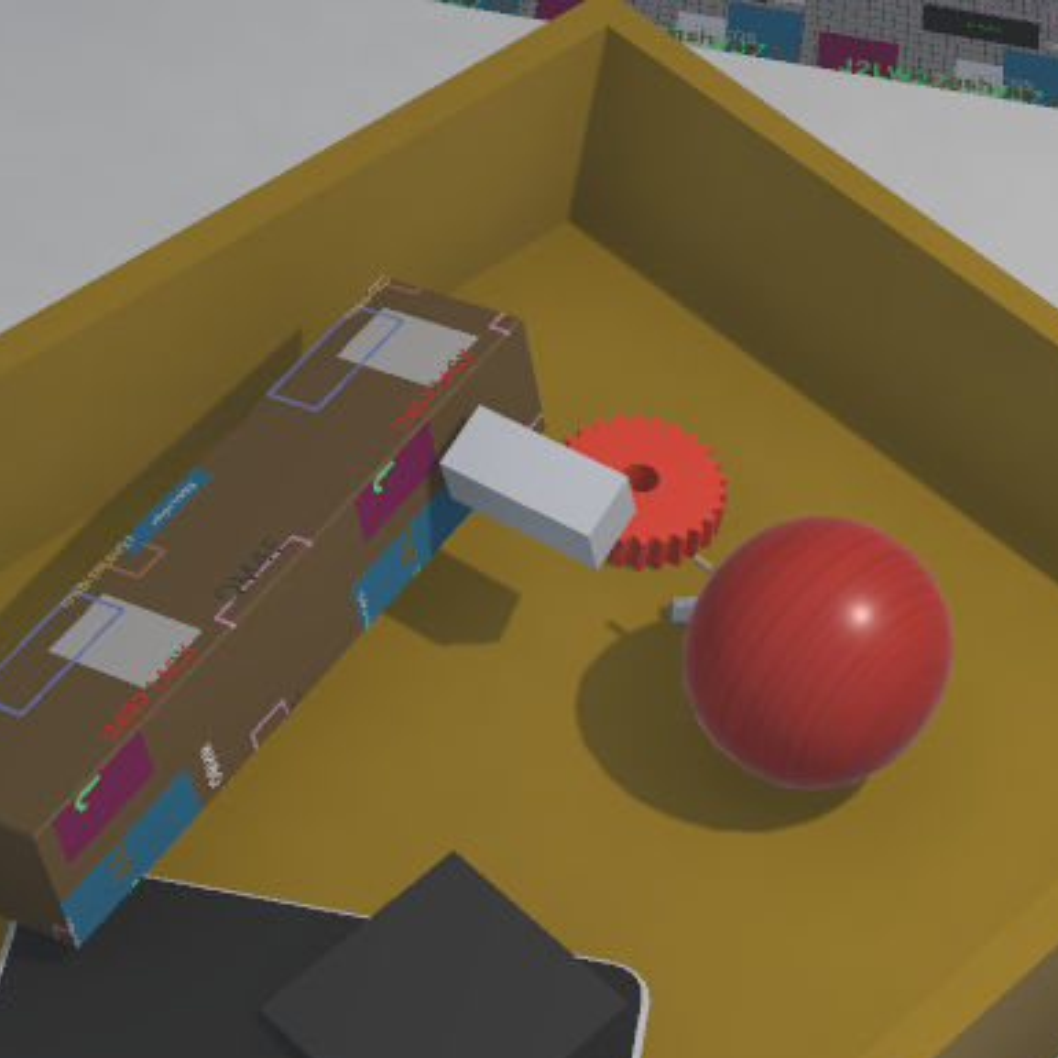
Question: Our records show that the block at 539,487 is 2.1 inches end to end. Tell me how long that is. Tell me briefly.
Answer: 2.1 inches end to end.

